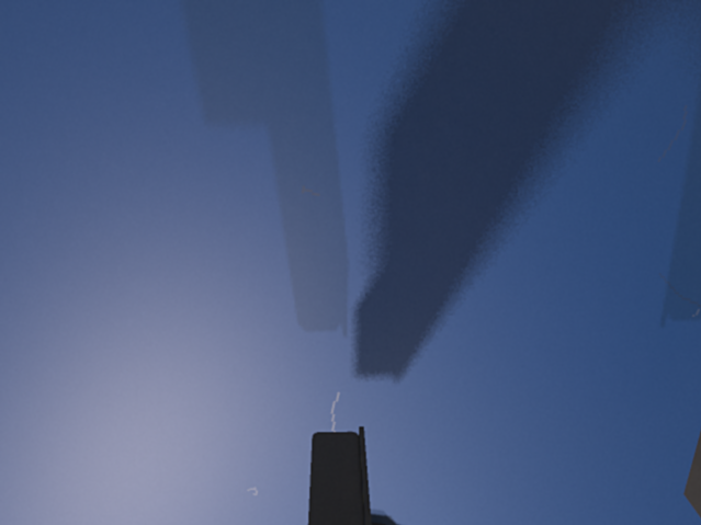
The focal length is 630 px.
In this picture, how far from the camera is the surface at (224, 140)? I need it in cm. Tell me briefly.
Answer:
I'd estimate 12.5 cm.
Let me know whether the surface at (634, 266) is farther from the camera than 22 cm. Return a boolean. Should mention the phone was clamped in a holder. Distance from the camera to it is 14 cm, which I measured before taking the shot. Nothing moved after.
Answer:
False
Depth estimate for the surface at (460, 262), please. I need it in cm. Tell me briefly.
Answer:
The depth is 13.8 cm.
